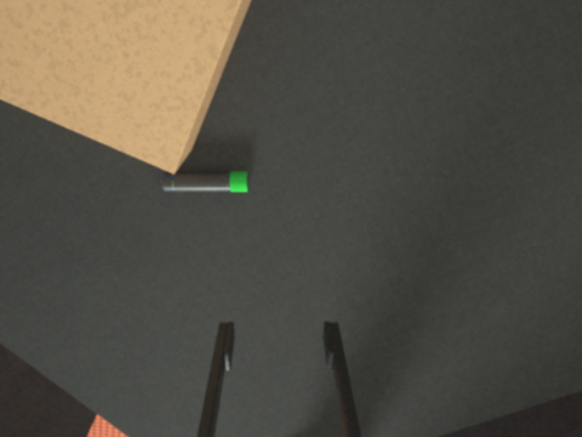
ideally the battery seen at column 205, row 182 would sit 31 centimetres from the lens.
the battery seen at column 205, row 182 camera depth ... 17 centimetres
